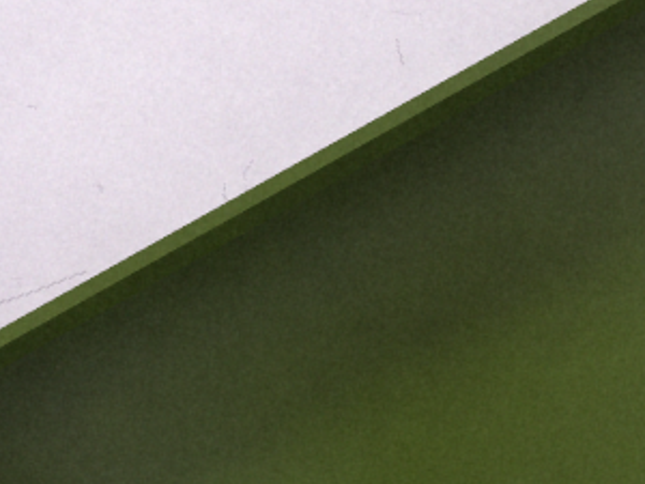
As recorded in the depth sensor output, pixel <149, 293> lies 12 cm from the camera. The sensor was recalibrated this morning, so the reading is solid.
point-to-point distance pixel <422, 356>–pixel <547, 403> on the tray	2.1 cm.
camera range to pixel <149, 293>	12 cm.
